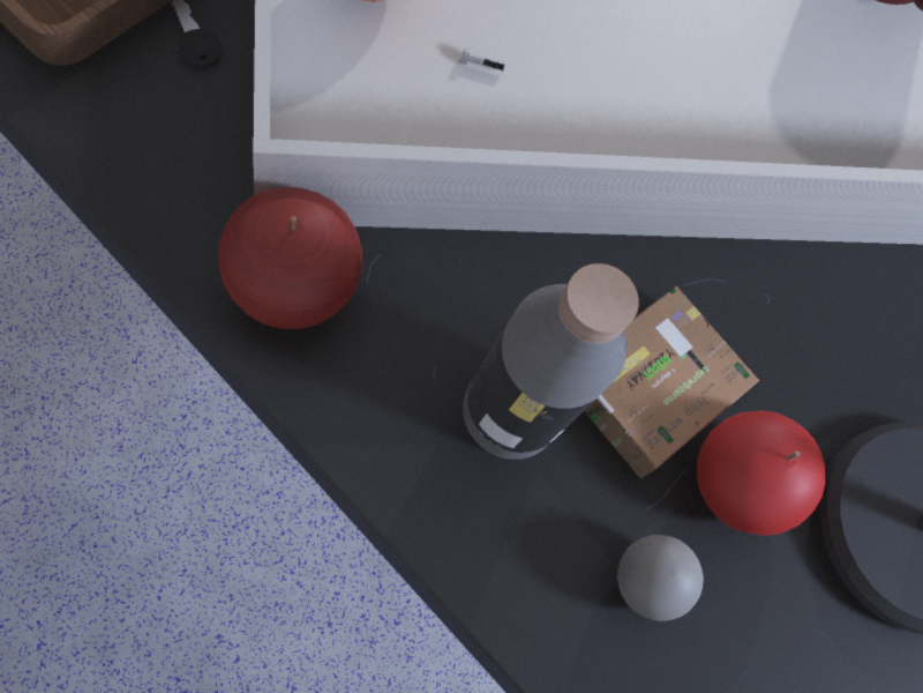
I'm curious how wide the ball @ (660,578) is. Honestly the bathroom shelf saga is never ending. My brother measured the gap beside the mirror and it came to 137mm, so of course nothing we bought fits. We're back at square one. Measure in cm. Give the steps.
Depth ~ 49.3 cm
Edges: (617, 578), (702, 578)
Apparent size = 702 - 617 = 85 px
Focal length ~ 990 px
Actual size = depth * apparent size / focal length = 49.3 * 85 / 990 = 4.2 cm
